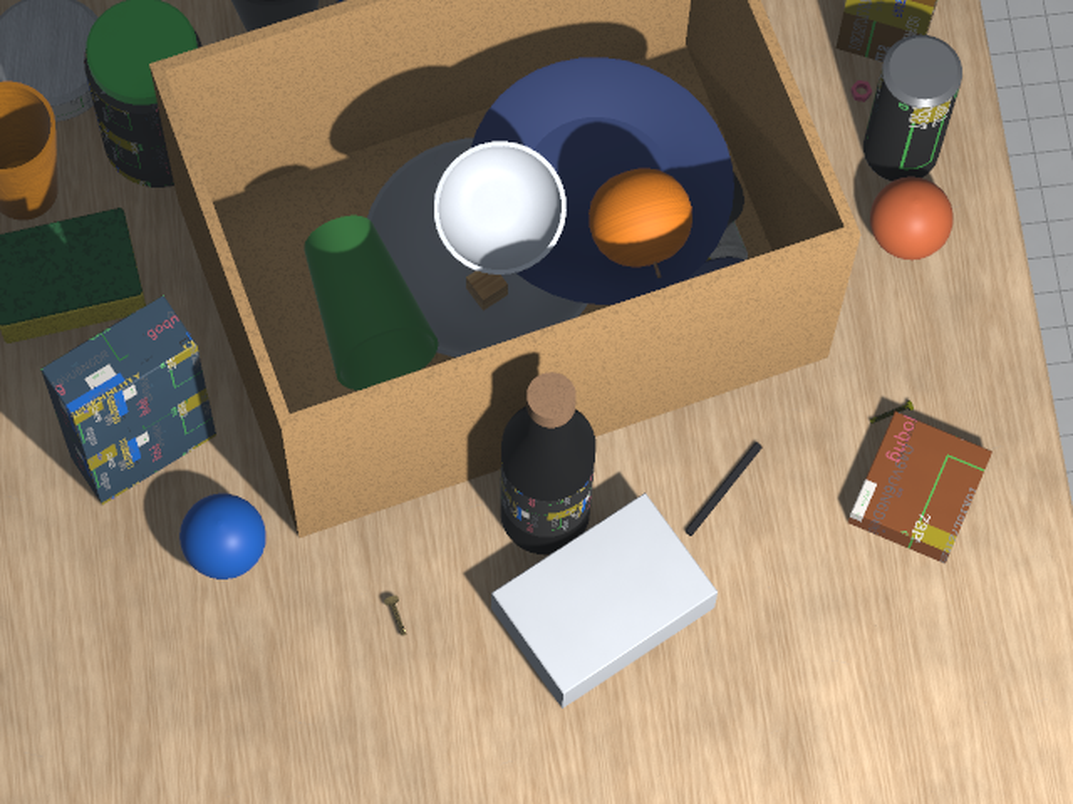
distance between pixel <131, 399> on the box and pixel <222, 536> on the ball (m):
0.12
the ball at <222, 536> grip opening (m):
0.06
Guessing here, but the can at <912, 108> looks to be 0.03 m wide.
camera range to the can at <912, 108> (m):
2.31
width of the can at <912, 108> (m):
0.05
